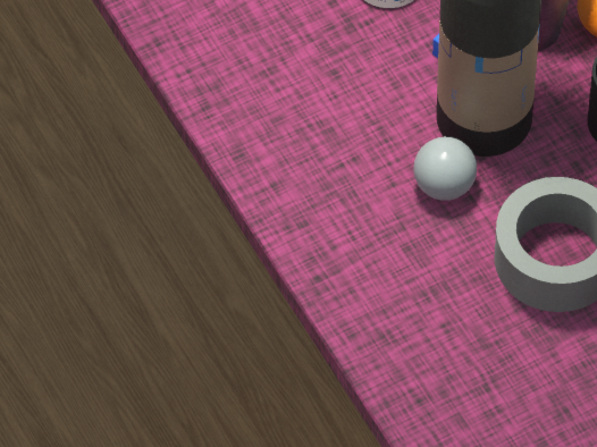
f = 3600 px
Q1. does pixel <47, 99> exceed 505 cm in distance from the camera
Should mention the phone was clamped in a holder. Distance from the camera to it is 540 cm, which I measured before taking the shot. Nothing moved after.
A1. Yes

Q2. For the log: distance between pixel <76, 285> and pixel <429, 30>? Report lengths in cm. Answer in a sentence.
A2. It comes to 124 cm.

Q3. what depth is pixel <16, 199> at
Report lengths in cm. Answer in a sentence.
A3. That's 530 cm.

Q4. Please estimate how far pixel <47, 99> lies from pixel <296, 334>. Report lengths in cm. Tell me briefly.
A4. 56 cm

